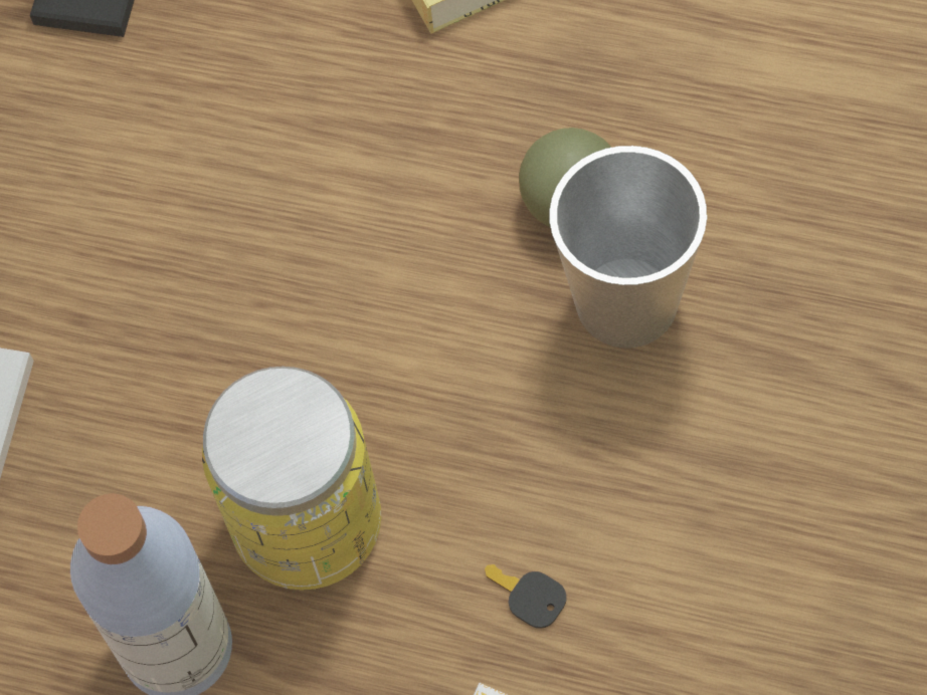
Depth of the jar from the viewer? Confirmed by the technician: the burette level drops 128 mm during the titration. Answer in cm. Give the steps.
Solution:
True size ≈ 7.8 cm
Opposite edges: (219, 508), (366, 447)
Size in the image = √((366 − 219)² + (508 − 447)²) = 159 px
Focal length ≈ 2440 px
Depth = focal length × true size / size in the image = 2440 × 7.8 / 159 = 119.7 cm
